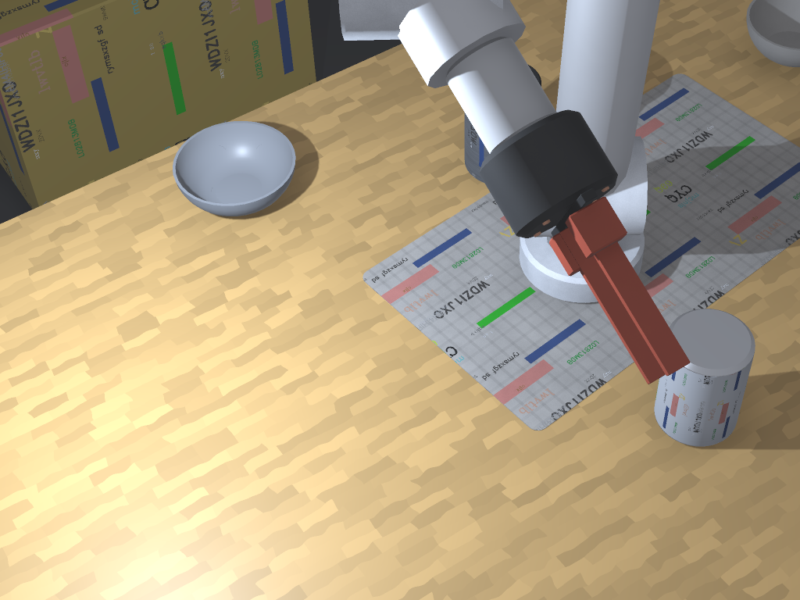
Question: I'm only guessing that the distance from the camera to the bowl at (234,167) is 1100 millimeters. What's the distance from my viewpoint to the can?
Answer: 1140 millimeters.

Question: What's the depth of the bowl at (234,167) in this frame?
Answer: 1468 millimeters.

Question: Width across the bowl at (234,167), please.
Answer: 126 millimeters.

